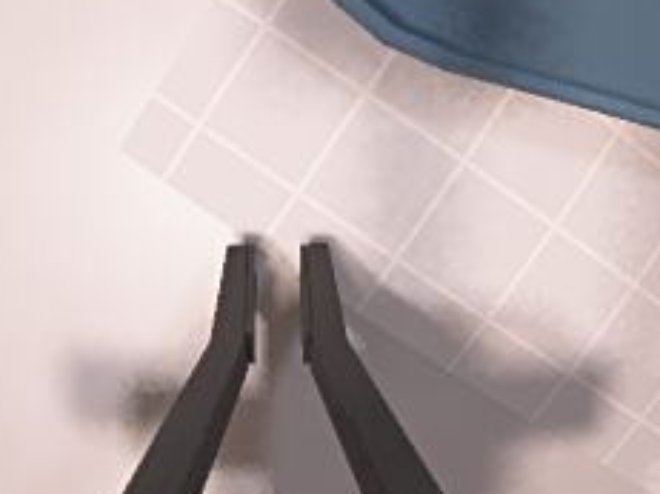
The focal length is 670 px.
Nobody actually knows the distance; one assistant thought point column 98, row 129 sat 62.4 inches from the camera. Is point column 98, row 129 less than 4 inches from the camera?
no

